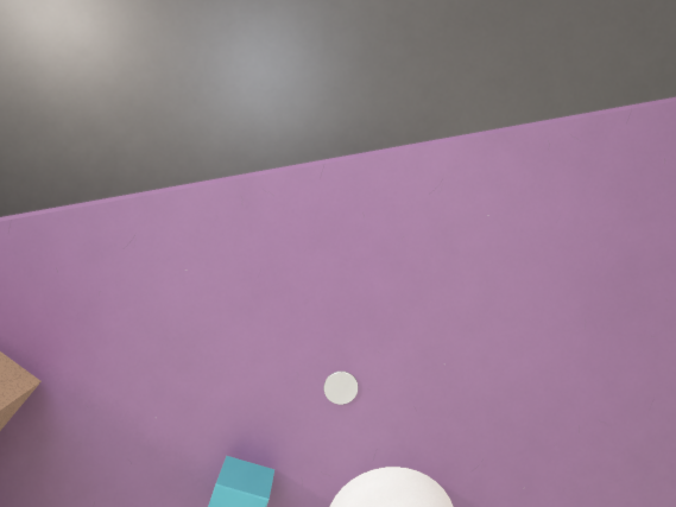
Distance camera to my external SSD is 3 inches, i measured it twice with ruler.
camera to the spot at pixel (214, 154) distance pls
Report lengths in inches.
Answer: roughly 41 inches
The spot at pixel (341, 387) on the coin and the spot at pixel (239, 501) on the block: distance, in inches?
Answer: roughly 3 inches
